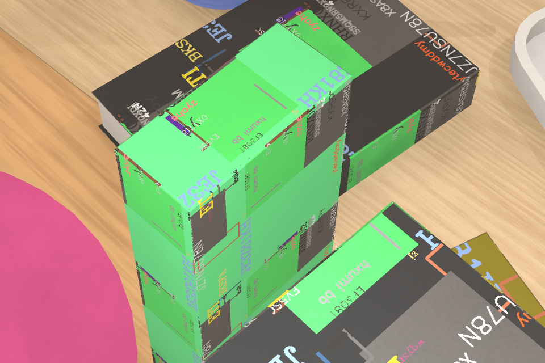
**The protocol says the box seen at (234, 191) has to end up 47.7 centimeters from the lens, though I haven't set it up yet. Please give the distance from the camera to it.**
38.9 centimeters

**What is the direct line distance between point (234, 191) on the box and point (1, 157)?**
25.5 centimeters

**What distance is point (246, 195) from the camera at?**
39.9 centimeters

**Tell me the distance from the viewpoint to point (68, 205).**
58.7 centimeters

